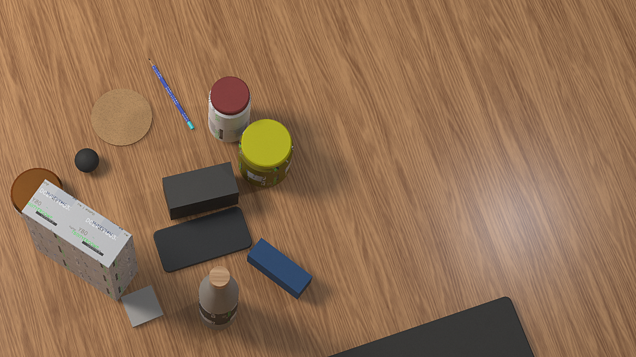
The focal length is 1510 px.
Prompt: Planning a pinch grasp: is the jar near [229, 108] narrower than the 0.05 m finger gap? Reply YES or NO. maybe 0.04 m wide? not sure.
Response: NO

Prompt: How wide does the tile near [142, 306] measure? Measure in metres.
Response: 0.05 m

